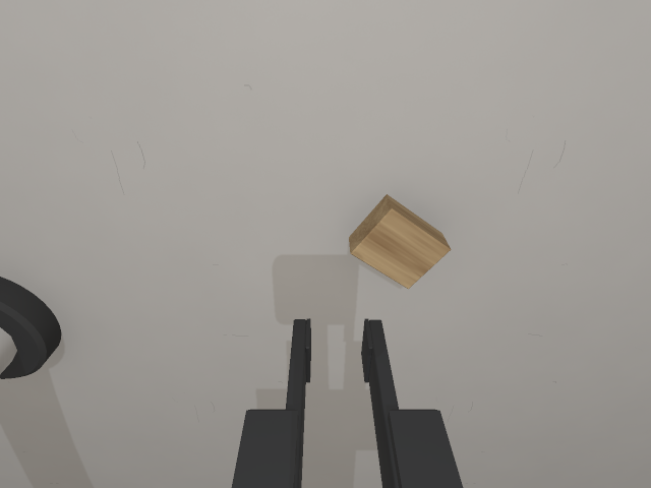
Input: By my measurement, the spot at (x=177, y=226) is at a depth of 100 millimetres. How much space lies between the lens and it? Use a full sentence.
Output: The spot at (x=177, y=226) has a depth from the camera of 100 millimetres.
